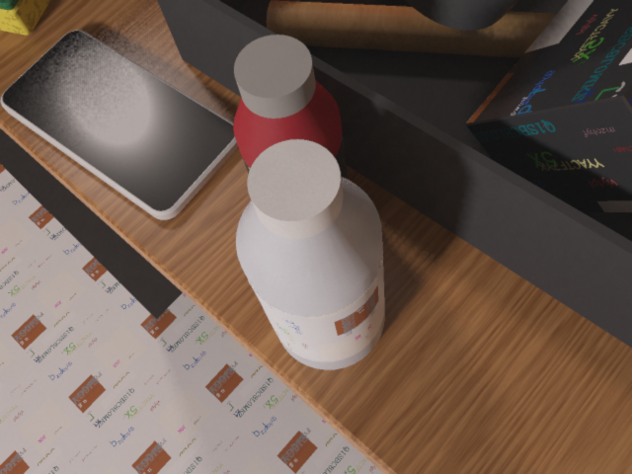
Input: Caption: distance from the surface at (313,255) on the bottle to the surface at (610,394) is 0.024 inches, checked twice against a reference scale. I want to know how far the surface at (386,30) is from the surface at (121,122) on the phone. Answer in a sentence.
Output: They're about 6.3 inches apart.
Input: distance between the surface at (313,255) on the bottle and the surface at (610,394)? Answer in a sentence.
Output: Roughly 6.7 inches. The 0.024 inches figure must have the wrong number or unit.
